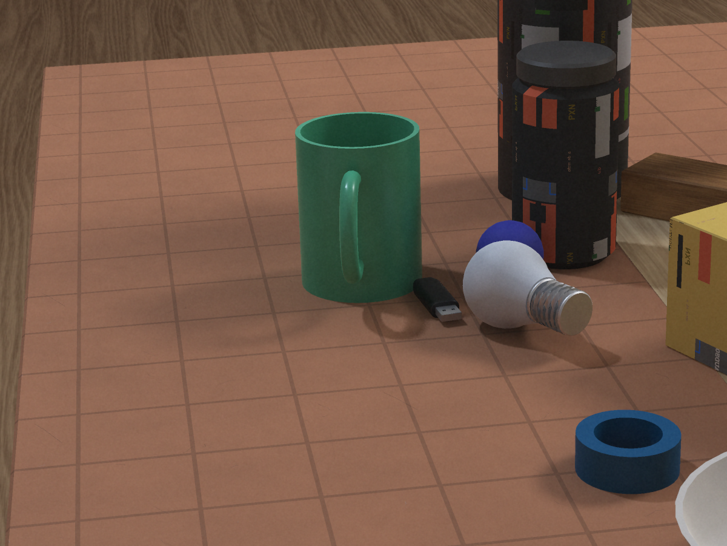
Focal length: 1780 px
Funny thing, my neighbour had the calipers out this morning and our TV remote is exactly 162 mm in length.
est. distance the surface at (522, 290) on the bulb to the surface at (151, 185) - 377 mm
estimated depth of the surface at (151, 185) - 1245 mm
